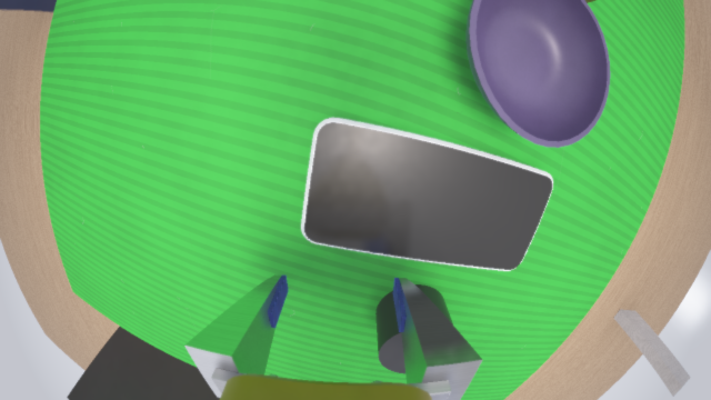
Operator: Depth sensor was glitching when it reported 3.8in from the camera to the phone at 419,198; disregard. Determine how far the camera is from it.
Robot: I'd estimate 5.4in.
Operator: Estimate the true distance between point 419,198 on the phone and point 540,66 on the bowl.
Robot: roughly 4.1in
